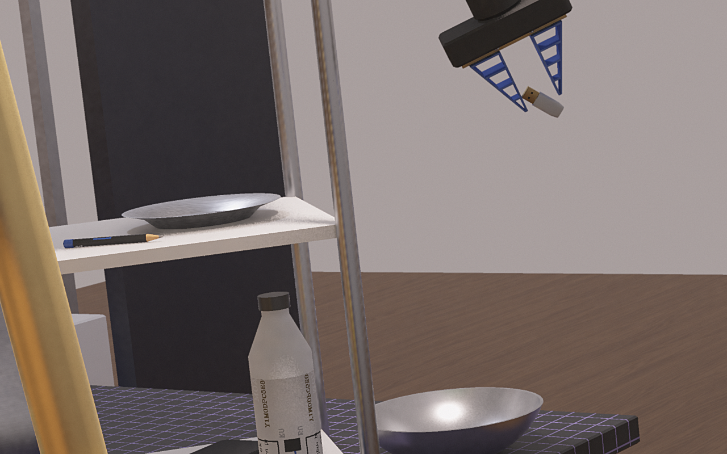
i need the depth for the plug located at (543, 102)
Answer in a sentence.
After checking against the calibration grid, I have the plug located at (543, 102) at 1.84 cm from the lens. 1.84 cm can't be right. It looks like about 1.84 m.
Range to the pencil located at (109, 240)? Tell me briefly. Roughly 1.88 m.
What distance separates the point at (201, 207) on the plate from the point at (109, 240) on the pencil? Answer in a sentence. My estimate is 0.18 m.
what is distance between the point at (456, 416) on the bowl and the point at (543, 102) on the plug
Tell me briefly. About 0.42 m.
